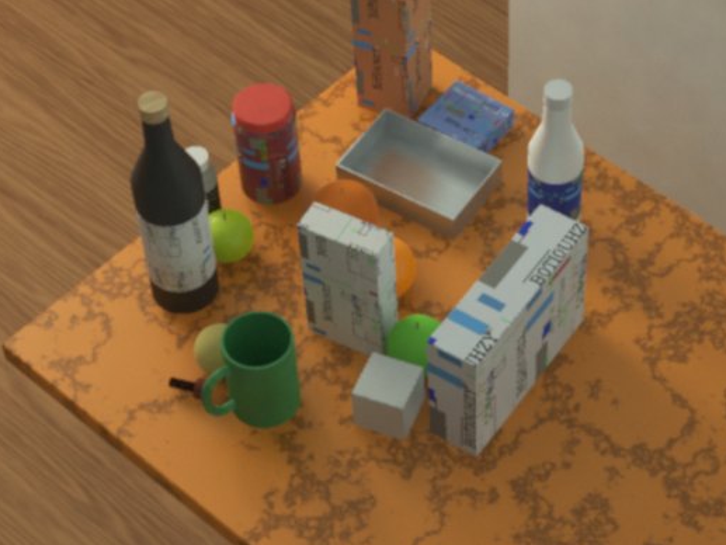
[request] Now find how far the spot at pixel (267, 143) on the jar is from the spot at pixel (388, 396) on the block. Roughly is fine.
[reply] approximately 0.3 meters
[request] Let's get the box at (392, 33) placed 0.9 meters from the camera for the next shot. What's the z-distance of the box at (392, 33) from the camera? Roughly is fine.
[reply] approximately 2.4 meters
